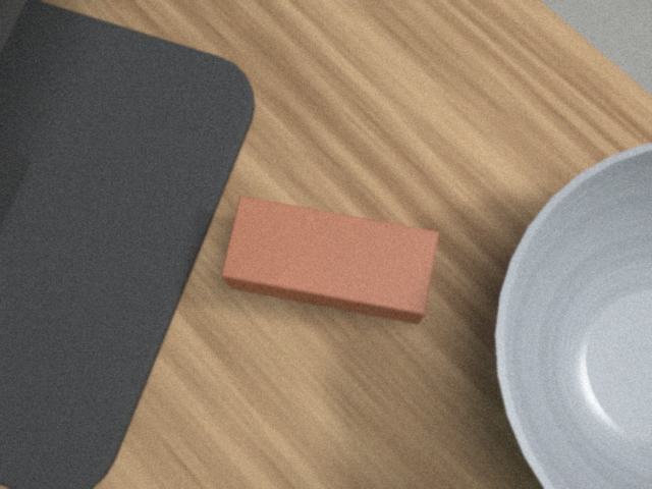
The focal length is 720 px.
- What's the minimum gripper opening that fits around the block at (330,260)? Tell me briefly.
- About 4.2 cm.
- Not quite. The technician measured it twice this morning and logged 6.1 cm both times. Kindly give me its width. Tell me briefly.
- 6.1 cm
